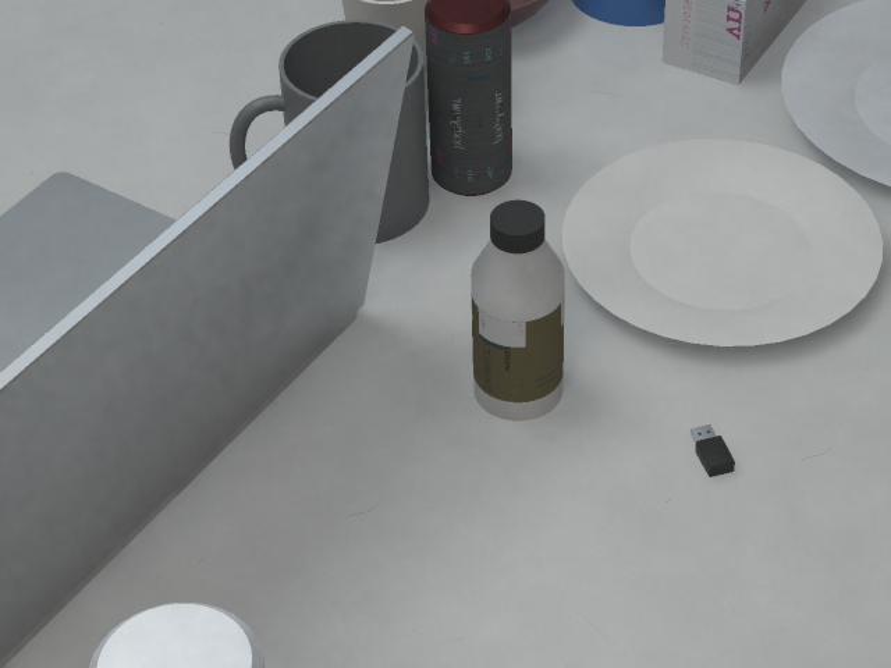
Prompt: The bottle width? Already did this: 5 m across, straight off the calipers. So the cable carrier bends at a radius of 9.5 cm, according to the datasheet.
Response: That 5 m doesn't fit this picture. I'd estimate 5 cm.

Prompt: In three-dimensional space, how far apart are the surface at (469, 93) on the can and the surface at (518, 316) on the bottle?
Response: 20.2 cm

